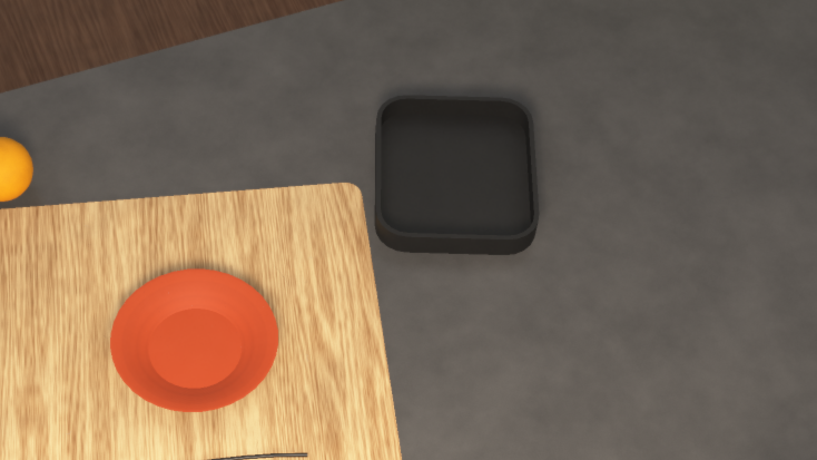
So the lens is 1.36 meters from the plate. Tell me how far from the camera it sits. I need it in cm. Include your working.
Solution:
Depth = 136.0 cm (as stated)
Answer: 136.0 cm
